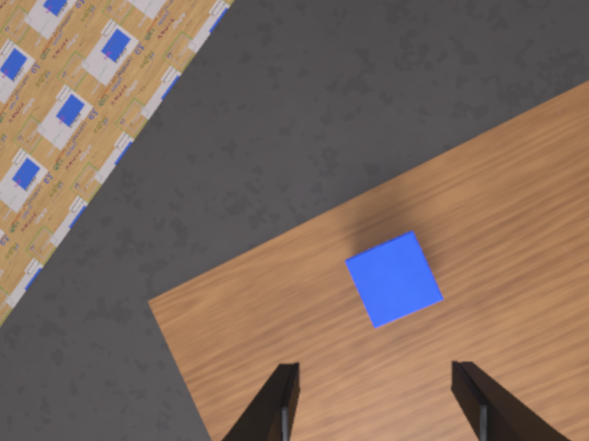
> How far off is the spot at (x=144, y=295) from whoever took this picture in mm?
282 mm
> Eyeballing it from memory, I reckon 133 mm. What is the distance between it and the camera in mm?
282 mm
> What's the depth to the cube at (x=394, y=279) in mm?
210 mm
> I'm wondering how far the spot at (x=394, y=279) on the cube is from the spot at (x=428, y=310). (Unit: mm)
48 mm
